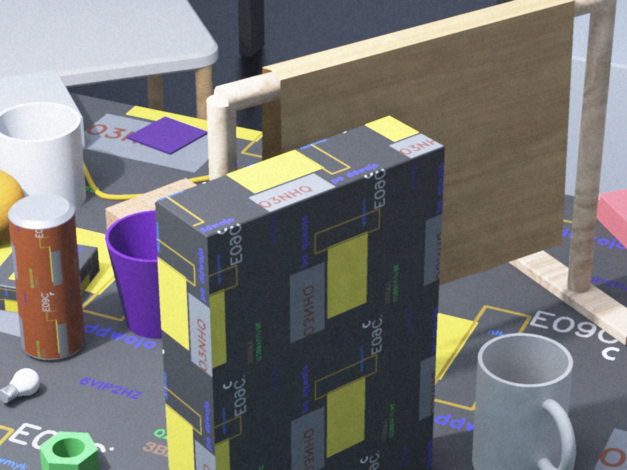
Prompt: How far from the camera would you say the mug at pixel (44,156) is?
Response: 1630 millimetres.

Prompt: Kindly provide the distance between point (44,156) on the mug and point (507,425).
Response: 565 millimetres.

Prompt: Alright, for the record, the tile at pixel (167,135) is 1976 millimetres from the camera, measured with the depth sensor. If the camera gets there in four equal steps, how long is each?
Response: 494 millimetres.

